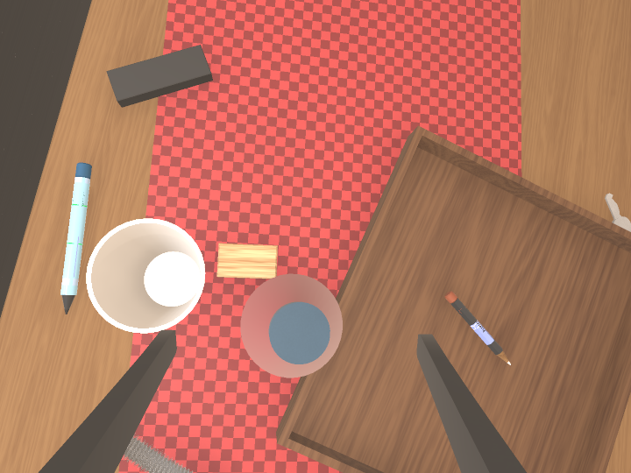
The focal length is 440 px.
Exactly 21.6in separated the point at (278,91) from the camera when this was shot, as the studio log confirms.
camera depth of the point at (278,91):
21.6in
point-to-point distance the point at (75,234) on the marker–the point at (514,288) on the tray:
20.4in
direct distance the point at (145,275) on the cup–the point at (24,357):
6in
